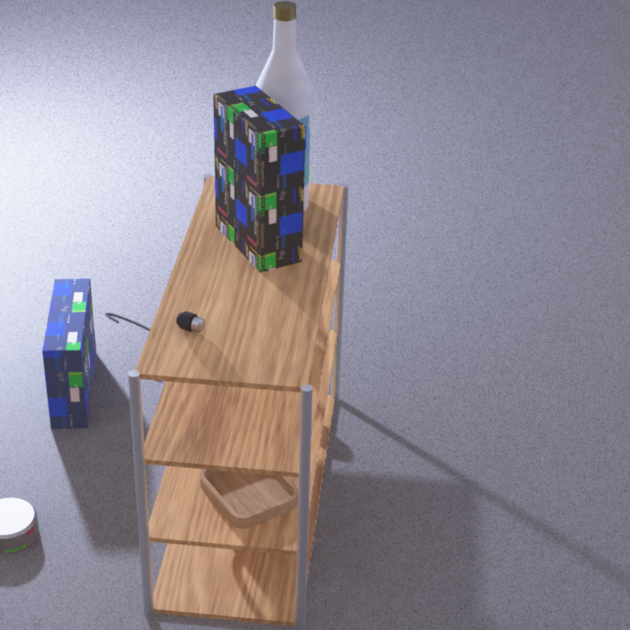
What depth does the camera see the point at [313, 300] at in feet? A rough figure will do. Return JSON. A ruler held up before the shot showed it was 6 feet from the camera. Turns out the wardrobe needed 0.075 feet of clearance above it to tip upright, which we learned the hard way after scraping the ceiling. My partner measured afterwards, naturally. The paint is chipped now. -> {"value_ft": 6}
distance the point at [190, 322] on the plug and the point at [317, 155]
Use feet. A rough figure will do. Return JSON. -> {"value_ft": 5}
